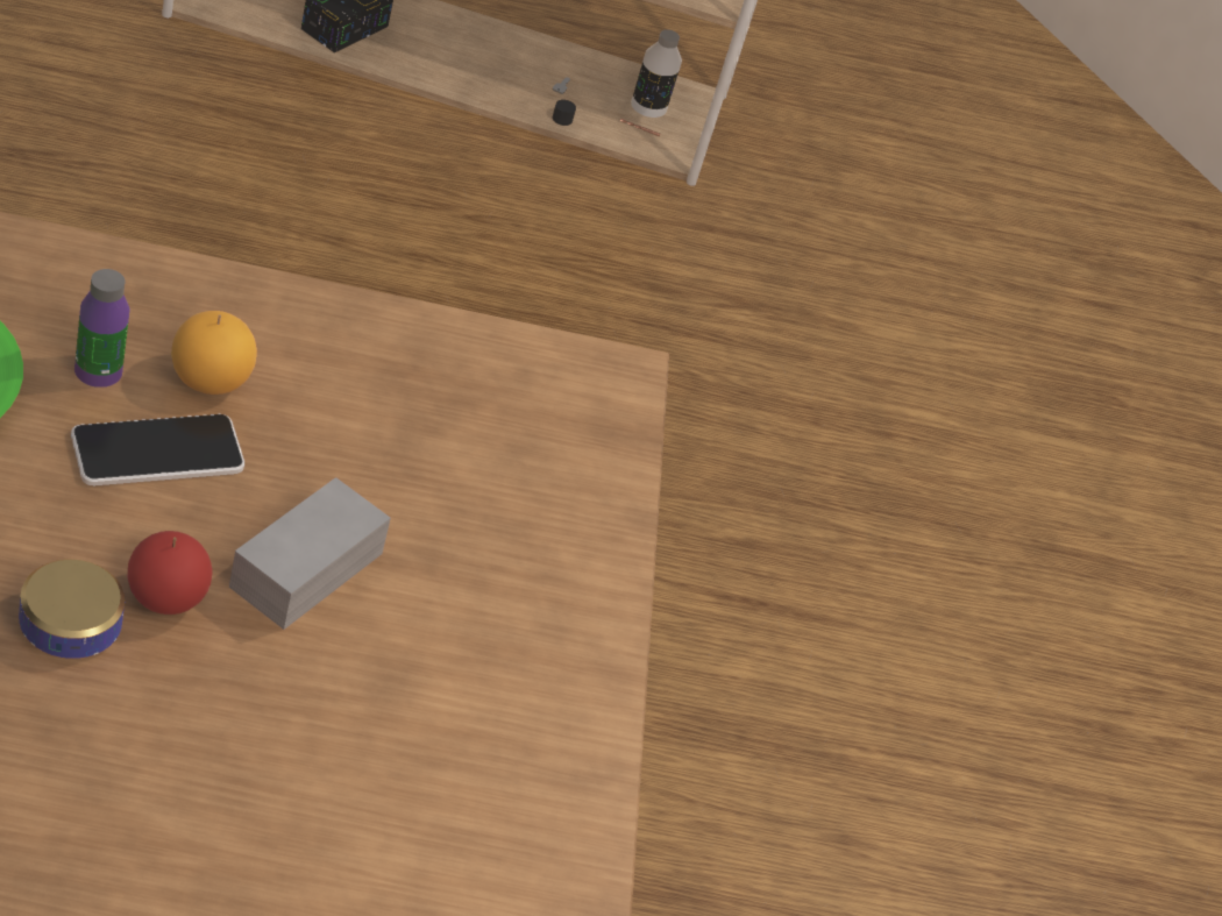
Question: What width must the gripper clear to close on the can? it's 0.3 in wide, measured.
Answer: 0.3 in can't be right. It looks like about 0.3 feet.

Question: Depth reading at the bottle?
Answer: 7 feet

